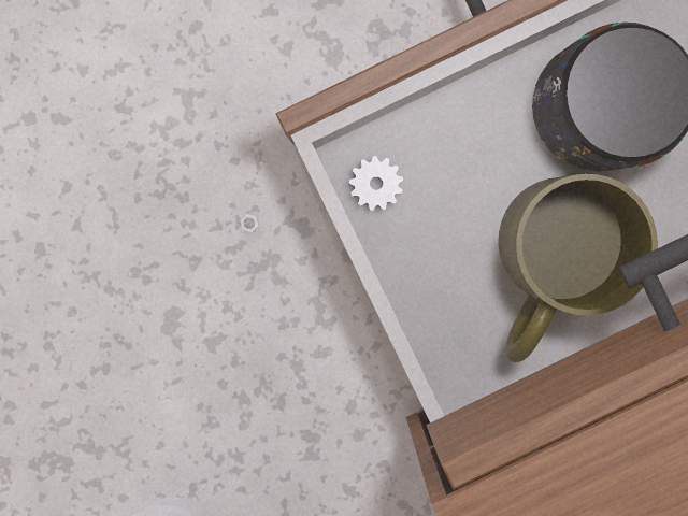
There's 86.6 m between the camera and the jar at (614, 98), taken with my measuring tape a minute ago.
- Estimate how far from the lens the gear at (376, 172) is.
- 97.3 centimeters
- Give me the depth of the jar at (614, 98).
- I think there's been a mix-up: it looks like 86.6 centimeters, not 86.6 m.
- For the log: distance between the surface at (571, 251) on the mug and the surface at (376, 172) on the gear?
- 12.1 centimeters
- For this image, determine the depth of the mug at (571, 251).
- 98.5 centimeters
